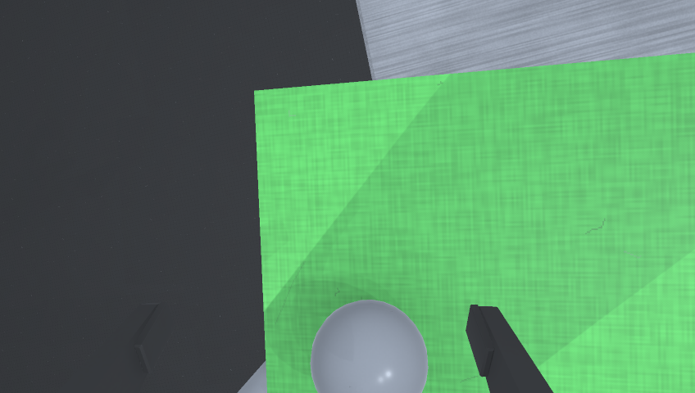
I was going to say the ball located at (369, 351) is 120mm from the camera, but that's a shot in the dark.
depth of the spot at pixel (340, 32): 1162mm
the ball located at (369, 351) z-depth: 164mm
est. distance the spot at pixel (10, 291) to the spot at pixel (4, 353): 231mm
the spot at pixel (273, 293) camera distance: 226mm
